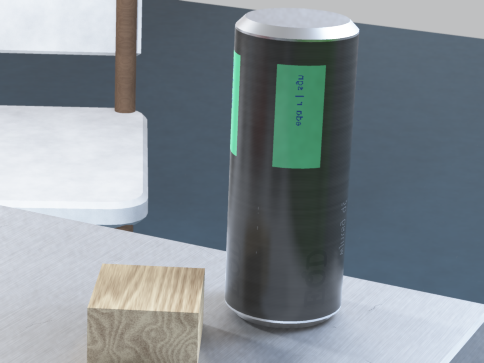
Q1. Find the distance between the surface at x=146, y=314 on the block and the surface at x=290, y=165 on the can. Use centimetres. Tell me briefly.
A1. Estimated: 9 centimeters.

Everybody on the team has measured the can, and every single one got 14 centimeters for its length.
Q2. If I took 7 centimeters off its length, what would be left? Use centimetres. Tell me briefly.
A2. That would be 7 centimeters.

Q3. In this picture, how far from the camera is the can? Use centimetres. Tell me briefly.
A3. It's 60 centimeters away.

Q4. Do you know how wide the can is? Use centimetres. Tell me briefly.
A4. 5 centimeters

